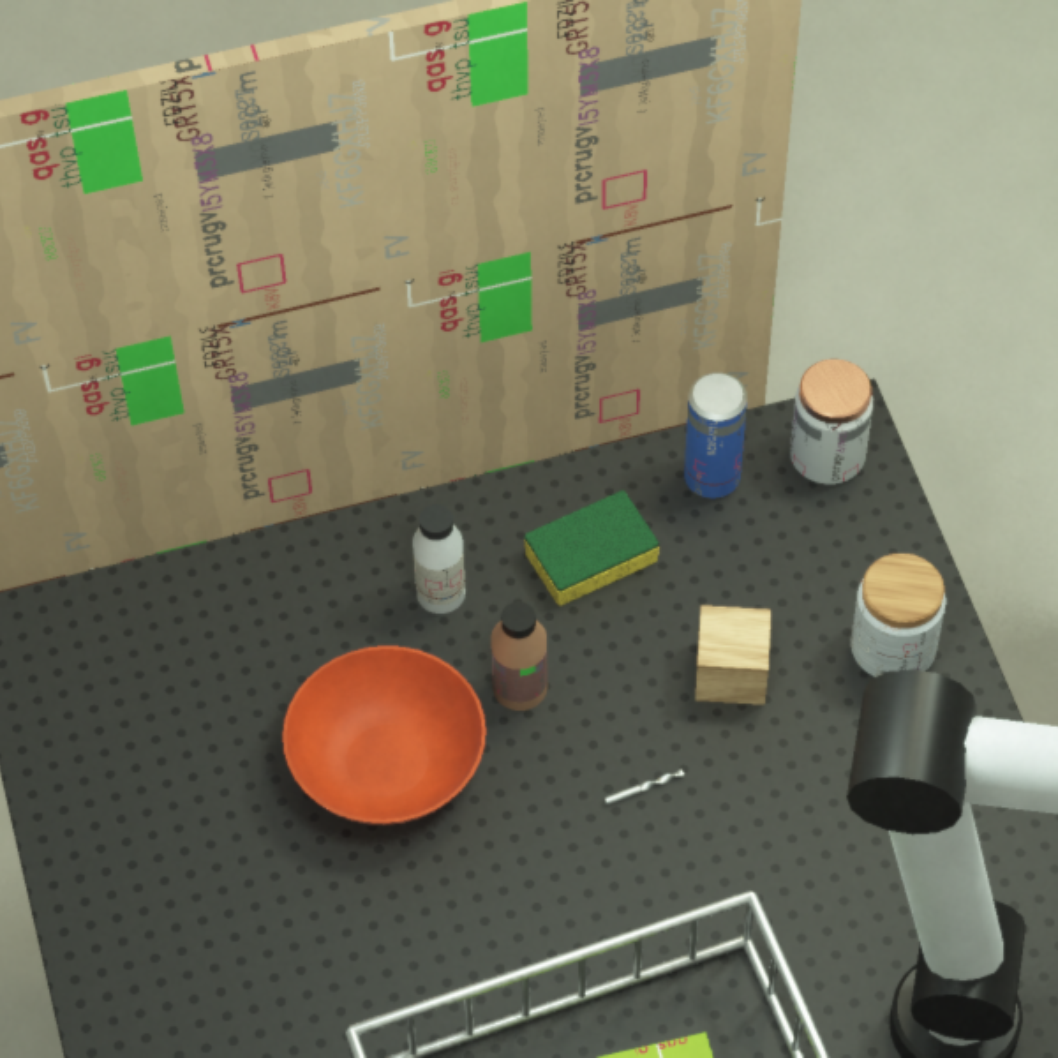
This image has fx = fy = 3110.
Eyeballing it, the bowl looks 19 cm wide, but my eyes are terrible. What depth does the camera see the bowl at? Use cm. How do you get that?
Actual size ≈ 16.9 cm
Edges: (317, 801), (451, 666)
Size in pixels = sqrt((451 - 317)^2 + (801 - 666)^2) = 190 px
Distance from the camera = focal length * actual size / size in pixels = 3110 * 16.9 / 190 = 276.6 cm
